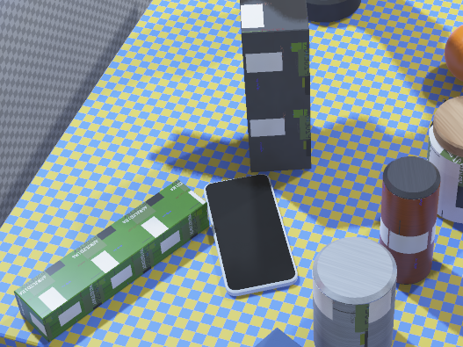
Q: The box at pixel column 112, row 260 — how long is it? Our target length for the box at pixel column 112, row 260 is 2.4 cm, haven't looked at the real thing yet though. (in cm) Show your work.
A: Distance ≈ 109.6 cm
Edge pixels: (26, 320), (198, 196)
Apparent span = √((198 − 26)² + (320 − 196)²) = 212 px
Focal length ≈ 1130 px
True span = distance × apparent span / focal length = 109.6 × 212 / 1130 = 20.6 cm
